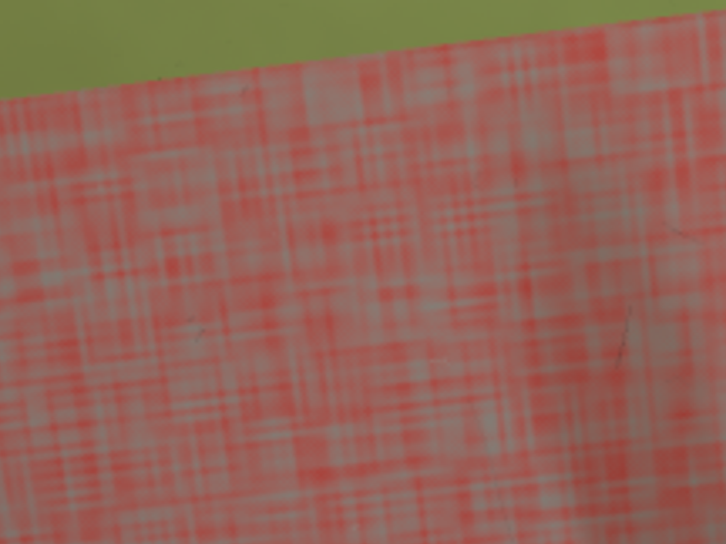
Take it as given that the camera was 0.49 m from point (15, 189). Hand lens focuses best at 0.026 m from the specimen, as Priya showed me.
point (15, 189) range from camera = 0.49 m
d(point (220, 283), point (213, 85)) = 0.072 m
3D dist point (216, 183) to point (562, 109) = 0.13 m
